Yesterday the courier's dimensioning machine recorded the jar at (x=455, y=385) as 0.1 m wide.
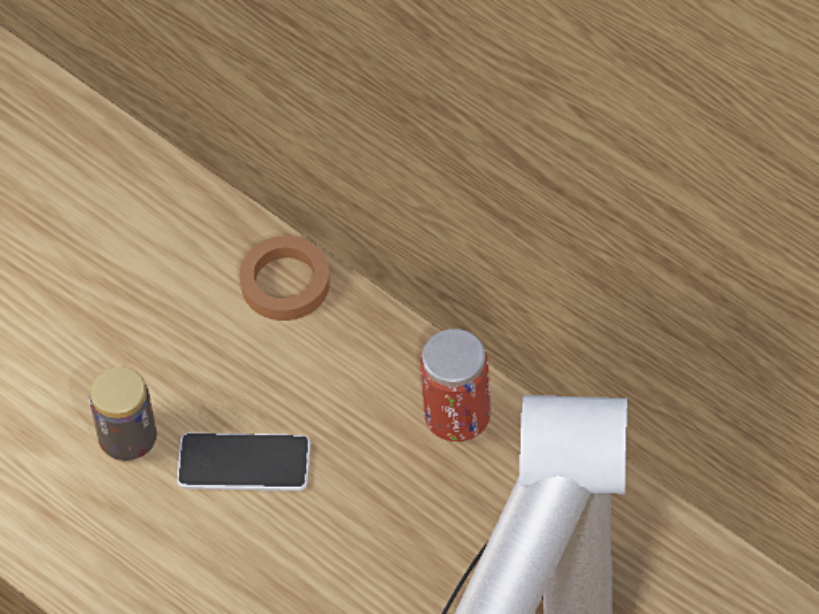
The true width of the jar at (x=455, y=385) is 0.1 m.
